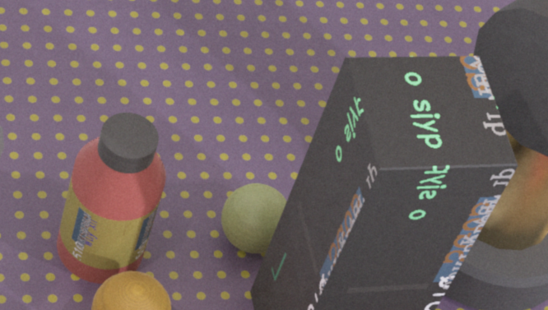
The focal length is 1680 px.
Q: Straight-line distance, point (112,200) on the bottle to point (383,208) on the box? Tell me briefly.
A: Estimated: 16.3 cm.
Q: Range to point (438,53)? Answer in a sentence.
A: The camera is 109.6 cm from point (438,53).
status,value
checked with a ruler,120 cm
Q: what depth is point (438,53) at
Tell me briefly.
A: Based on your figure, 120 cm.
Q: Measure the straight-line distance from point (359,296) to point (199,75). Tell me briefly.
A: Straight line: 27 cm.
